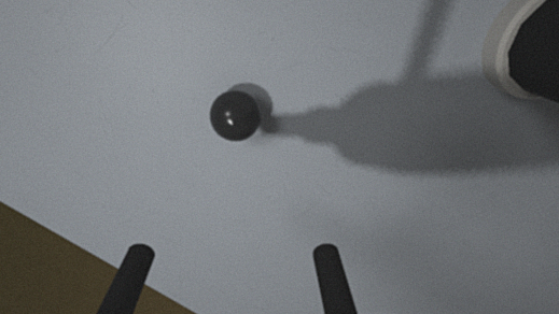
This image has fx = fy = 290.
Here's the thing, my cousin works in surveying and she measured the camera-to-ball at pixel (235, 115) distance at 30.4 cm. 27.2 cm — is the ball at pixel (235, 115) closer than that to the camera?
no
